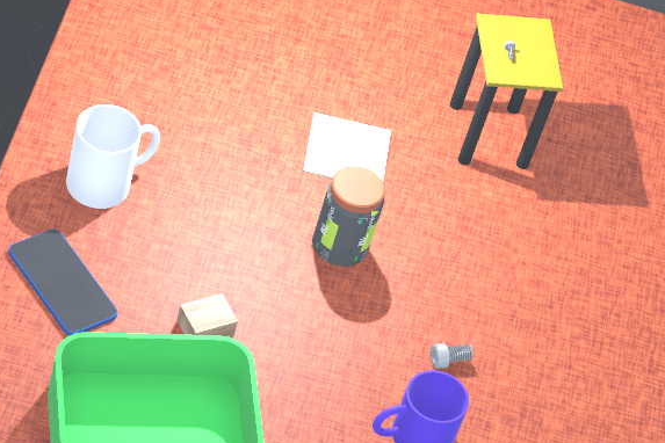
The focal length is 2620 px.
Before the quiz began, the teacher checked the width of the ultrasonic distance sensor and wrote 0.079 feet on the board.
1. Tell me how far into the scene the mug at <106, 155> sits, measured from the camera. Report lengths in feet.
10.5
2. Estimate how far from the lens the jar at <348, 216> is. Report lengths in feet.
10.6
